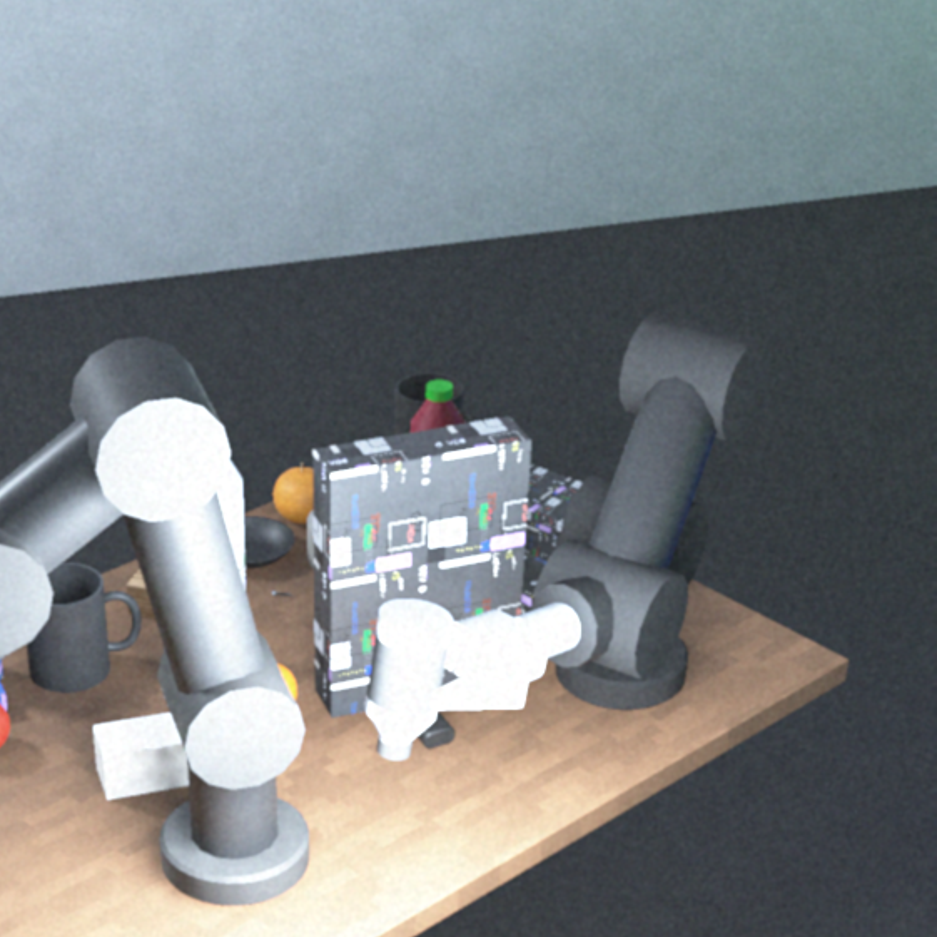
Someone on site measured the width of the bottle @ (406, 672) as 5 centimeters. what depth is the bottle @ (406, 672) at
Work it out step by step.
Physical span ≈ 5.0 cm (as stated)
Opposite edges: (369, 673), (440, 685)
Span in pixels = √((440 - 369)² + (685 - 673)²) = 72 px
Focal length ≈ 2070 px
Distance from the camera = focal length · physical span / span in pixels = 2070 · 5.0 / 72 = 143.8 cm
